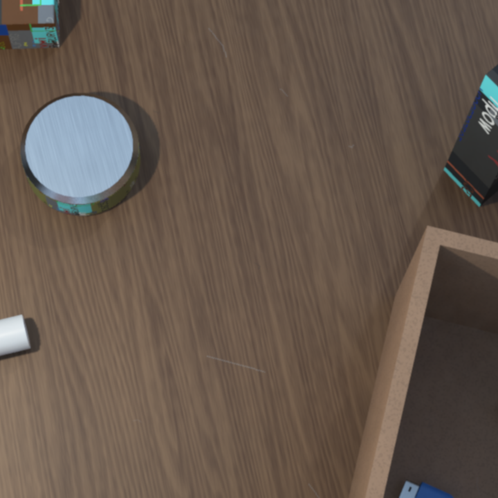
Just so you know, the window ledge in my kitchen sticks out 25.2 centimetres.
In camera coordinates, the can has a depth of 112.7 centimetres.
